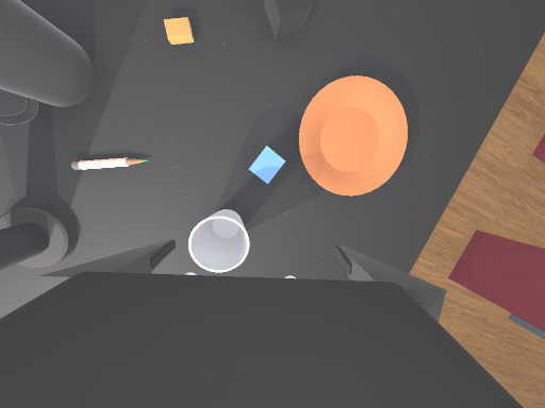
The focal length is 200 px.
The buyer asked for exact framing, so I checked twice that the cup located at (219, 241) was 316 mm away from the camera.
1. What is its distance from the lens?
316 mm.
